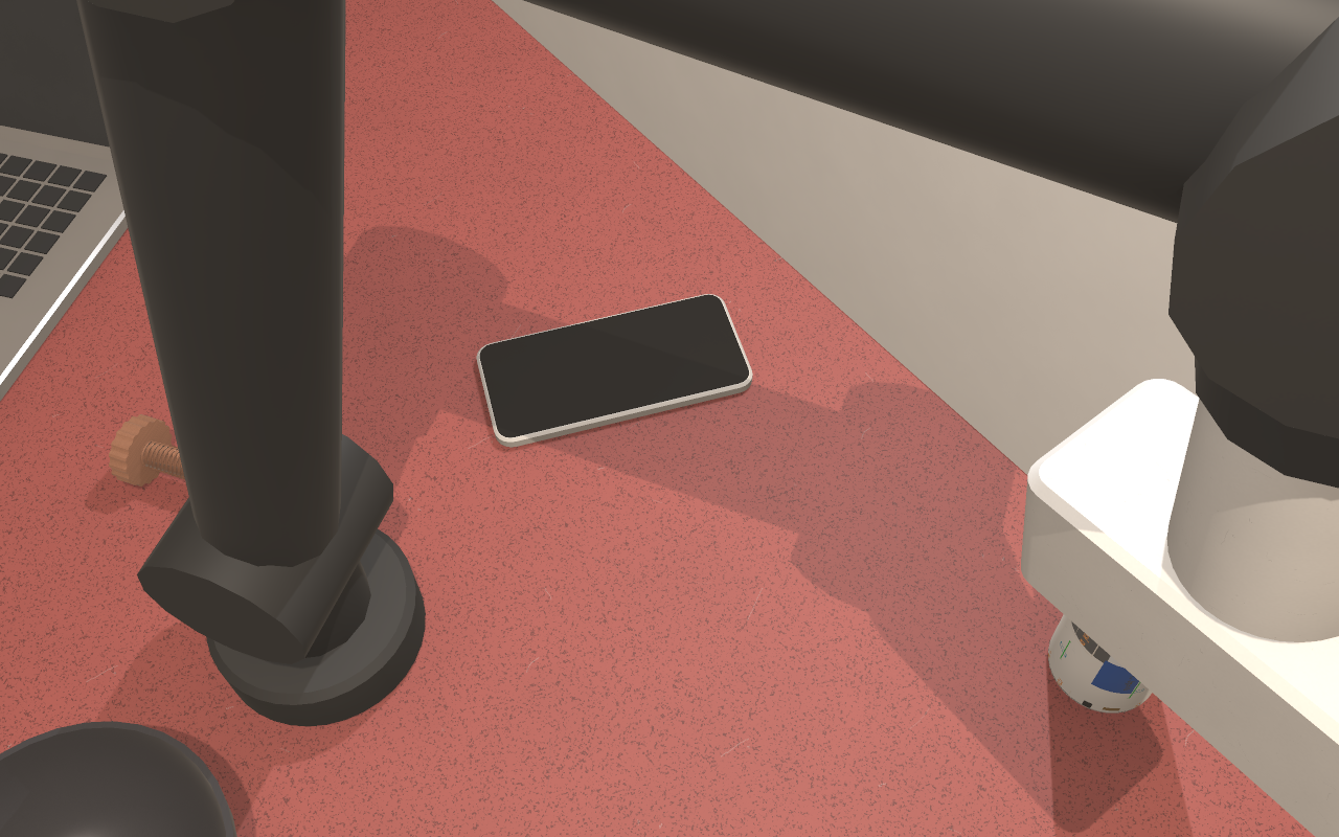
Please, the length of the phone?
about 153 mm
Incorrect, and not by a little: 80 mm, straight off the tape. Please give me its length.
80 mm
